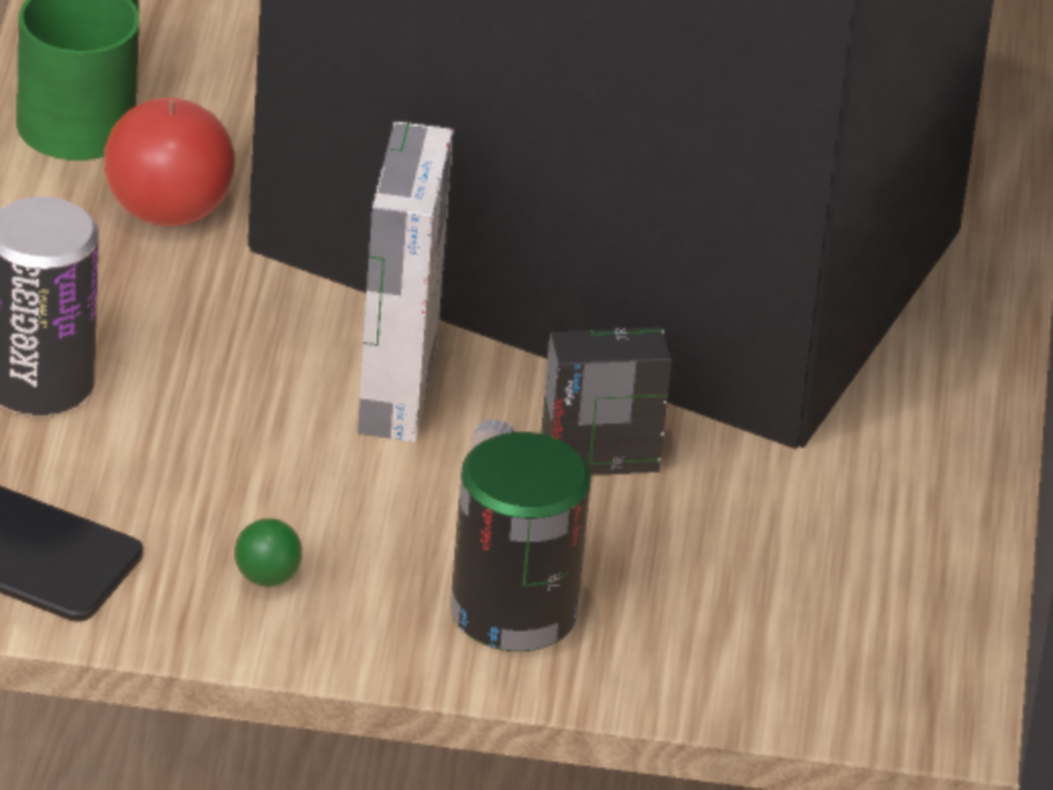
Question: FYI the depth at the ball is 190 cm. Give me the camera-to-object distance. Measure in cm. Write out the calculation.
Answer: Distance ≈ 190.0 cm, as given
So the depth is 190.0 cm.
